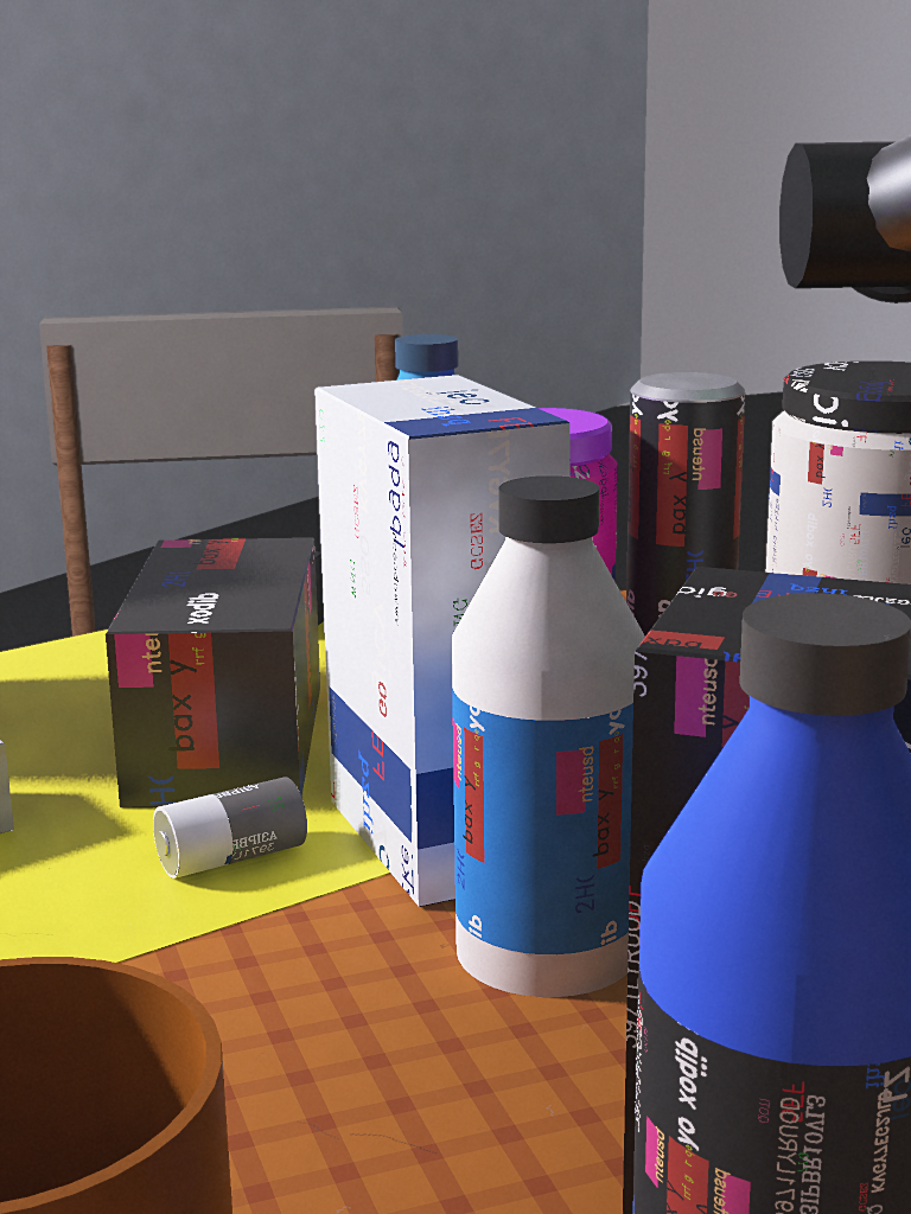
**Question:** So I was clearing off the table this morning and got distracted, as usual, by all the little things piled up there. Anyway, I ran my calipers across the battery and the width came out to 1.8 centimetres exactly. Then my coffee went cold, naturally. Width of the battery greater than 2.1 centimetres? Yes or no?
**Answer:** no

